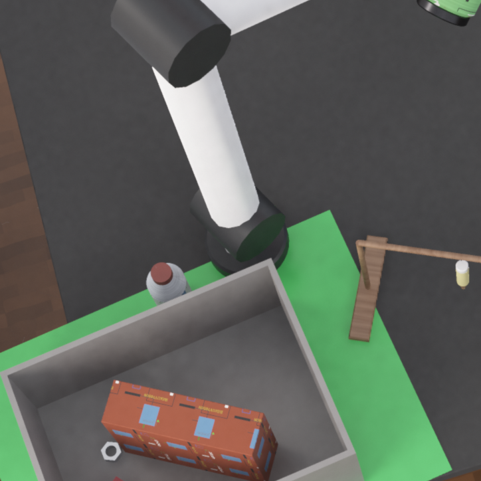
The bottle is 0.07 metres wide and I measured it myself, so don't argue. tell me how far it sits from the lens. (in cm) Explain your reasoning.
Physical size ≈ 7.0 cm (given)
Edges: (148, 288), (183, 273)
Size in the image = sqrt((183 - 148)^2 + (288 - 273)^2) = 38 px
Focal length ≈ 1760 px
Distance = focal length * physical size / size in the image = 1760 * 7.0 / 38 = 324.2 cm
